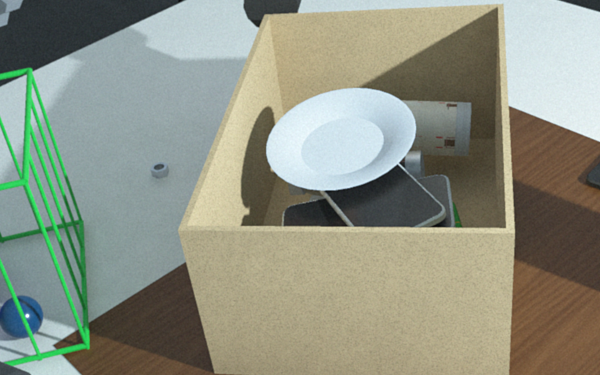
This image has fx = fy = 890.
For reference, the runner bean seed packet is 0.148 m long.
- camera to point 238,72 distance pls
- approximately 1.265 m
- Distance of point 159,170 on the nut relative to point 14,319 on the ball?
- approximately 0.288 m
